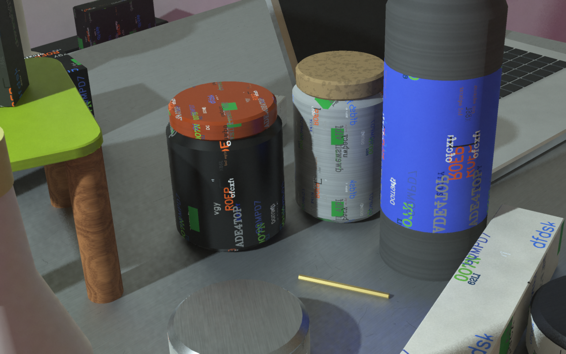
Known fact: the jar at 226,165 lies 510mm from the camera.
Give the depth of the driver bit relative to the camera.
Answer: 503mm from the camera.
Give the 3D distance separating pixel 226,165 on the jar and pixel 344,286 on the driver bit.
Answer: 104mm
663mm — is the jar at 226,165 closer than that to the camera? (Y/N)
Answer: Y
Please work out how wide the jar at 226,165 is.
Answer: 74mm wide.
